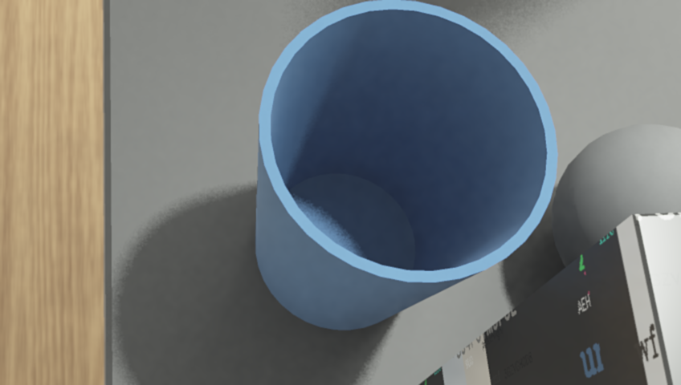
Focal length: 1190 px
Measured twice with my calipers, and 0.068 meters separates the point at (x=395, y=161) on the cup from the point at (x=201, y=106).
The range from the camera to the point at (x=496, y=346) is 0.302 meters.
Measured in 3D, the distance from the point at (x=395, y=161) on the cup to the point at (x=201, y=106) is 0.068 meters.
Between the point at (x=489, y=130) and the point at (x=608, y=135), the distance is 0.057 meters.
